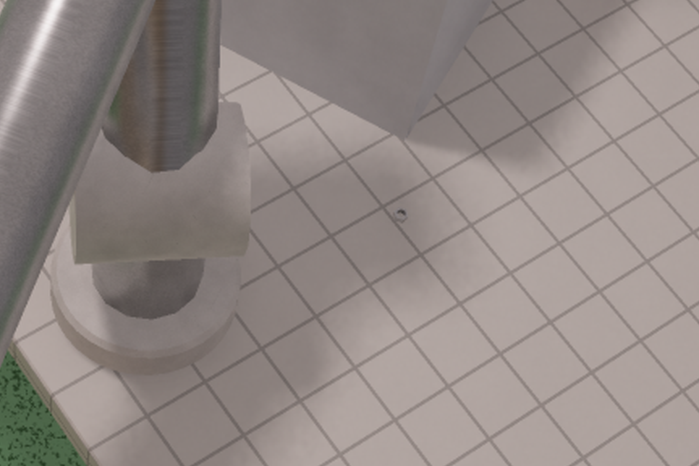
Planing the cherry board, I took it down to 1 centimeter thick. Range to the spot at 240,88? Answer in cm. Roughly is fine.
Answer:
Maybe 151 centimeters.
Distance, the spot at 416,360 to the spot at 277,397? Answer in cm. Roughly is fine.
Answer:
Just about 11 centimeters.
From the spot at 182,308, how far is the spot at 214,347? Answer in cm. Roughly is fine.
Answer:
It comes to 4 centimeters.
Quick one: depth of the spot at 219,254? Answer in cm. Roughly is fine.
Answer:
Roughly 128 centimeters from the viewpoint.
